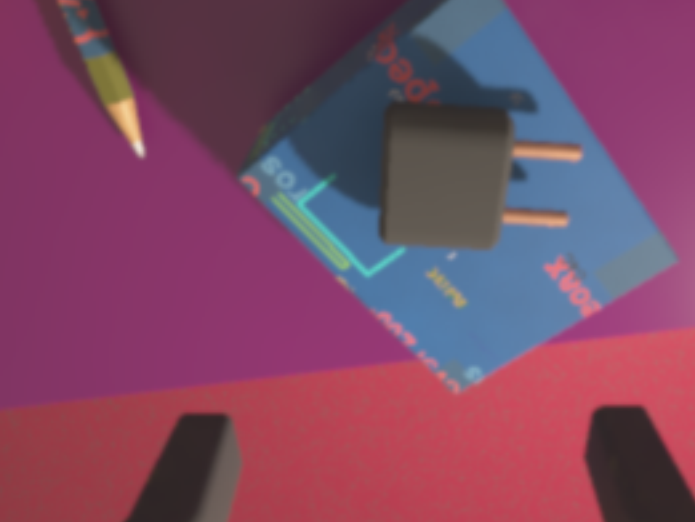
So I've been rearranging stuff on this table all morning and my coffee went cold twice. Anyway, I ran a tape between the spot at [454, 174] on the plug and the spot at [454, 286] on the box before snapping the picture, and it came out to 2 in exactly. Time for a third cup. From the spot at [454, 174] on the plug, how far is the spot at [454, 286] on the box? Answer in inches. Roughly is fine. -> 2 in.
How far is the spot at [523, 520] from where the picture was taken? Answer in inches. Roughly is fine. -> 54 in.
